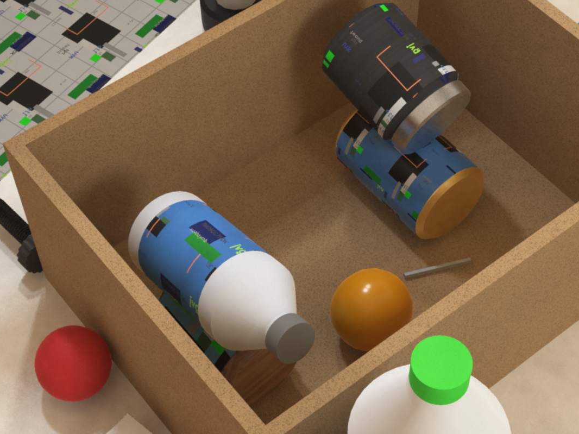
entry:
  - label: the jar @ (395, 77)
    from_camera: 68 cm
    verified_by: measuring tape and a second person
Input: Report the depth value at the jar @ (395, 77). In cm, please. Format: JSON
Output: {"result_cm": 68}
